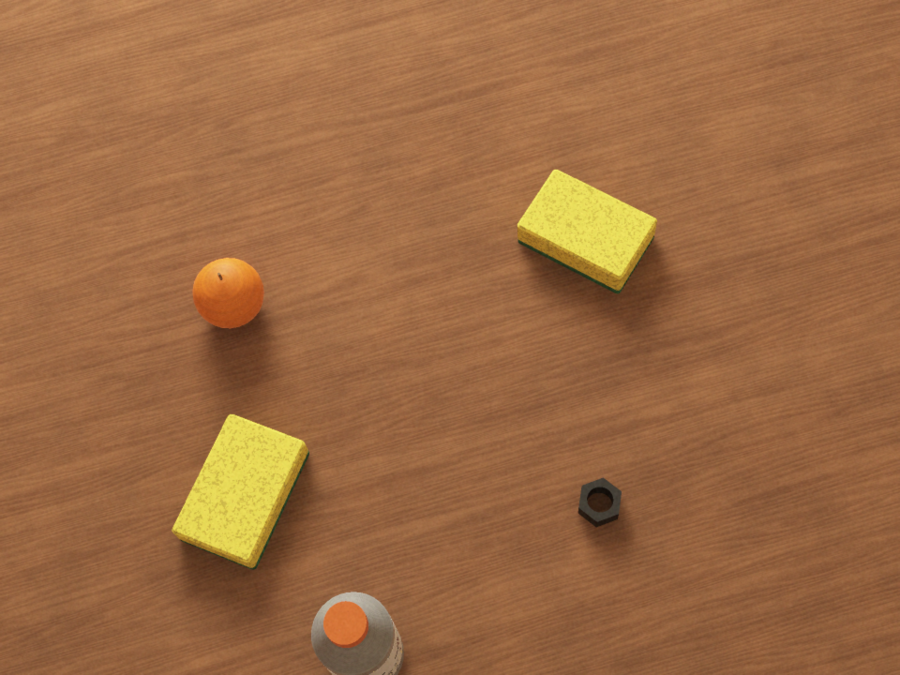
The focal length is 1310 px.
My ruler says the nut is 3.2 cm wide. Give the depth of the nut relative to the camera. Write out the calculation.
True span = 3.2 cm, as given
Endpoints: (579, 499), (618, 504)
Span in pixels = sqrt((618 - 579)^2 + (504 - 499)^2) = 39 px
Depth = focal length * true span / span in pixels = 1310 * 3.2 / 39 = 107.5 cm
